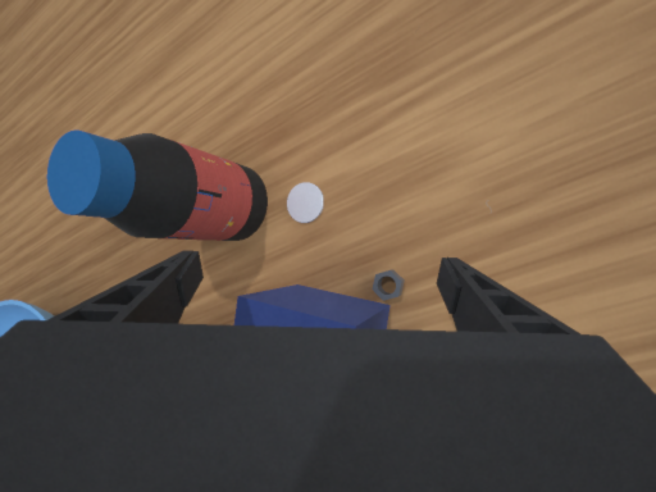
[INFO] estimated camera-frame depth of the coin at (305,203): 18.7 centimetres
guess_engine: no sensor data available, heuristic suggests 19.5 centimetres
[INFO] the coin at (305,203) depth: 18.7 centimetres
